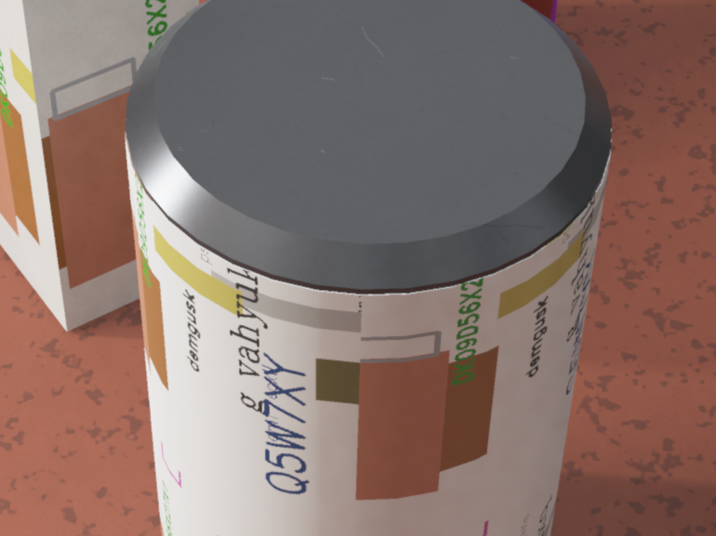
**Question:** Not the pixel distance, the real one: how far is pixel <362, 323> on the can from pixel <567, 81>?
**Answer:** About 1.8 inches.

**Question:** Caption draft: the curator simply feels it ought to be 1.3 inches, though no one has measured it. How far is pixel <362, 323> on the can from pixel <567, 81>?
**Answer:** About 1.8 inches.

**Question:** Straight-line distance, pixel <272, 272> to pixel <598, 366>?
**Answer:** About 6.3 inches.

